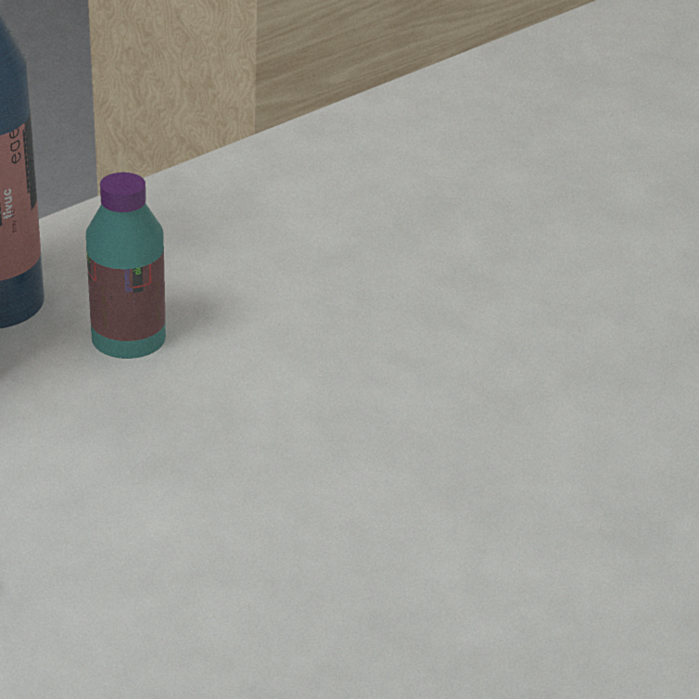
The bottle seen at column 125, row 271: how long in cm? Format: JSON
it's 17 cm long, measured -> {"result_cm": 17}
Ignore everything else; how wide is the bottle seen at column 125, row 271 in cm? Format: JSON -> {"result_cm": 6.6}
